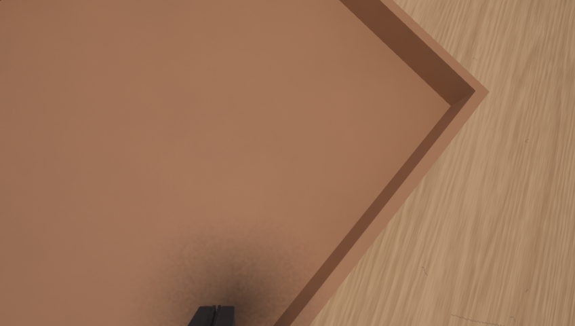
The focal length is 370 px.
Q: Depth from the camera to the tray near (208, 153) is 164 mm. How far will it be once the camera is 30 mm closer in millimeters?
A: 134 mm
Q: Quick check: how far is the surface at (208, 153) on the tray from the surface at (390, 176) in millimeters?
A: Around 88 mm
